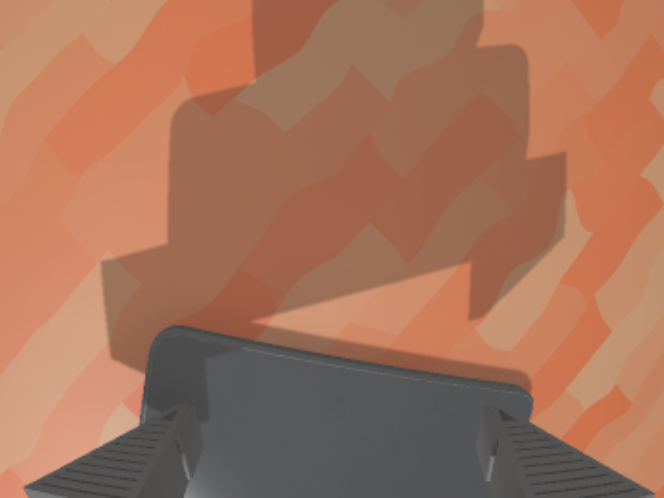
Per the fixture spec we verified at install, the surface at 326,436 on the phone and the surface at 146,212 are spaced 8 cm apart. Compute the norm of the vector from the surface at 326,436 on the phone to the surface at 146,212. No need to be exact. From what you told me, 8 cm.
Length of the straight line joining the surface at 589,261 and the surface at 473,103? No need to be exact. It comes to 7 cm.
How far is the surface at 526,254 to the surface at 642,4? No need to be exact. 11 cm
